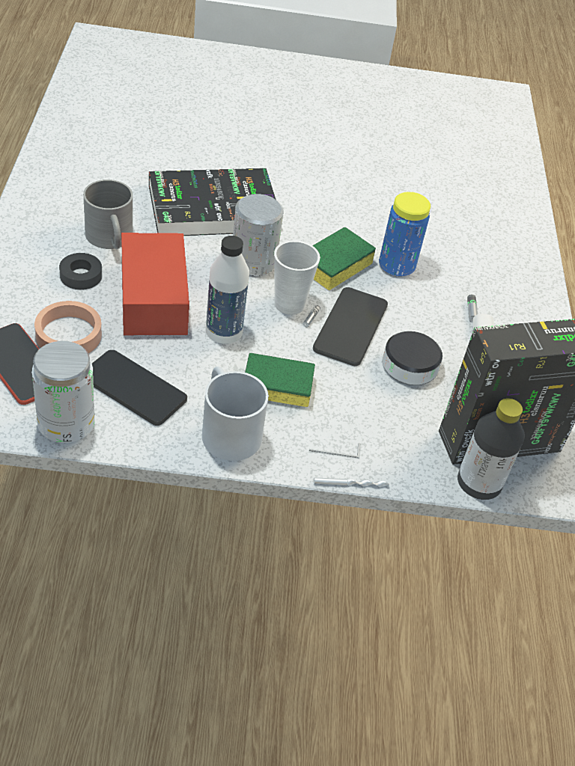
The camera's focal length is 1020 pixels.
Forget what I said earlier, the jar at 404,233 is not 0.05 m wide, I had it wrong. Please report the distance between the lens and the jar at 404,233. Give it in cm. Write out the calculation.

True span ≈ 6.1 cm
Edge pixels: (385, 229), (423, 238)
Span in pixels = sqrt((423 - 385)^2 + (238 - 229)^2) = 39 px
Depth = focal length * true span / span in pixels = 1020 * 6.1 / 39 = 159.5 cm
